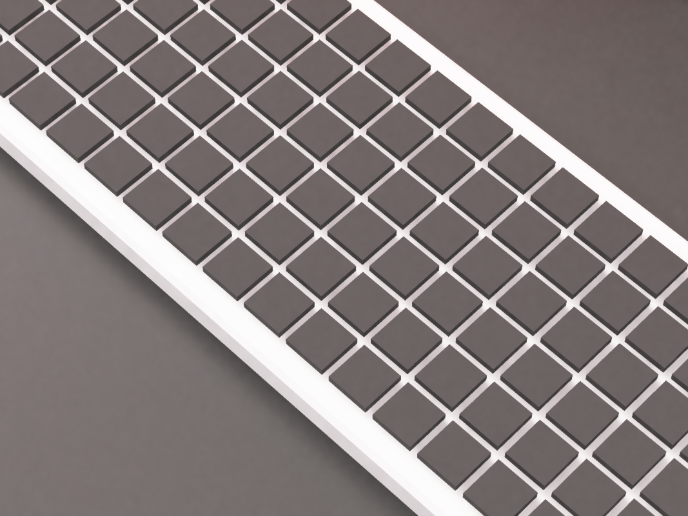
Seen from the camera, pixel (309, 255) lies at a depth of 66.7 cm.
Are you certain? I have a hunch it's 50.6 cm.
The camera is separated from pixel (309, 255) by 66.7 cm.
